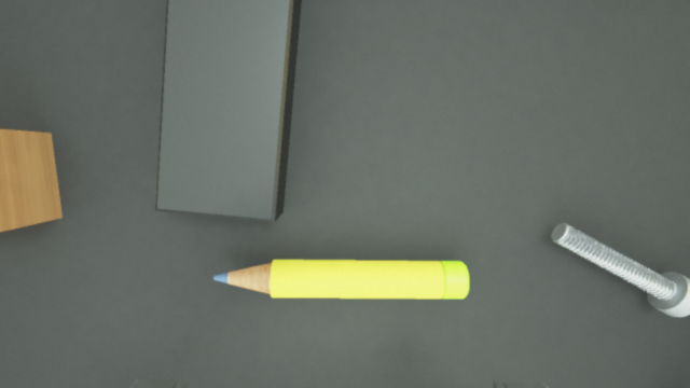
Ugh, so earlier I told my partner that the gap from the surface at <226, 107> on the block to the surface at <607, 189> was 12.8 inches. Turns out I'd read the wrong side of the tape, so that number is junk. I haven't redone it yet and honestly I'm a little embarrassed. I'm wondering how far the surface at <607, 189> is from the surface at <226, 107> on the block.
6.9 inches
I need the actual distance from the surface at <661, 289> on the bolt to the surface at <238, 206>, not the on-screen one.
7.5 inches
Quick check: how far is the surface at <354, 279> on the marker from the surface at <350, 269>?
0.2 inches
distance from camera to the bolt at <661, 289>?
6.9 inches
